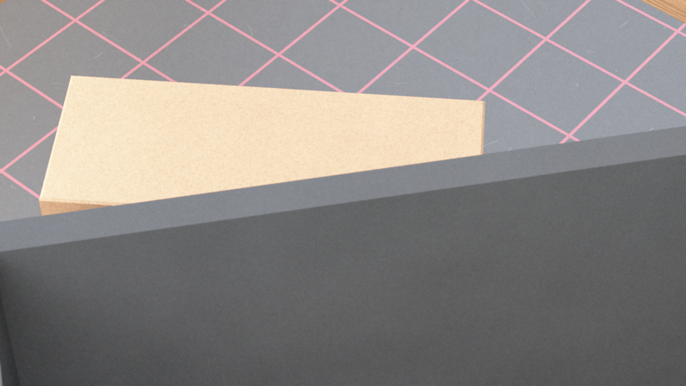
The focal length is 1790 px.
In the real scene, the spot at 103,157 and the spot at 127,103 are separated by 2.6 centimetres, point to point.
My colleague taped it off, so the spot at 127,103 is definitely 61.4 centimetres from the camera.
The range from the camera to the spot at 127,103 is 61.4 centimetres.
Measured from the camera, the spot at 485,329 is 45.9 centimetres away.
